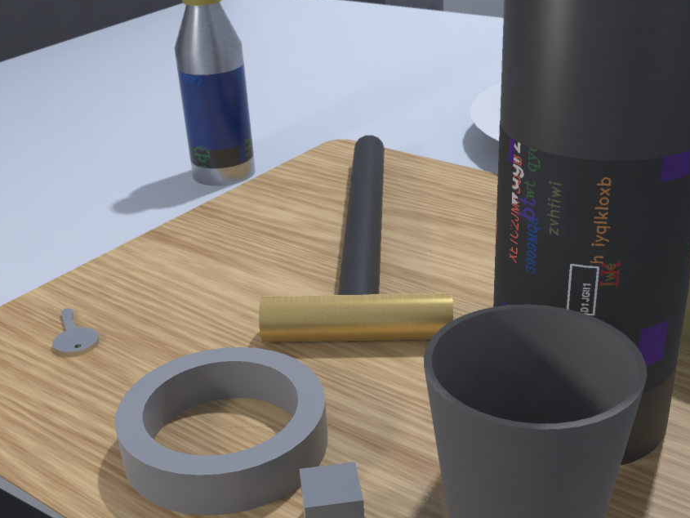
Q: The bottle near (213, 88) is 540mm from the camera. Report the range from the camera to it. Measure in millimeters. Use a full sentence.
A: The camera is separated from the bottle near (213, 88) by 540mm.
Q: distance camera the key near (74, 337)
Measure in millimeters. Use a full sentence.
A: The distance from the camera to the key near (74, 337) is 417mm.
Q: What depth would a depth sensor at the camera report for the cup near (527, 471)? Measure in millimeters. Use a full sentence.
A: Measured from the camera, the cup near (527, 471) is 242mm away.
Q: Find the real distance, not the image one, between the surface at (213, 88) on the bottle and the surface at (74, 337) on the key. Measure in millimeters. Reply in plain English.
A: Straight-line distance, the surface at (213, 88) on the bottle to the surface at (74, 337) on the key: 186mm.
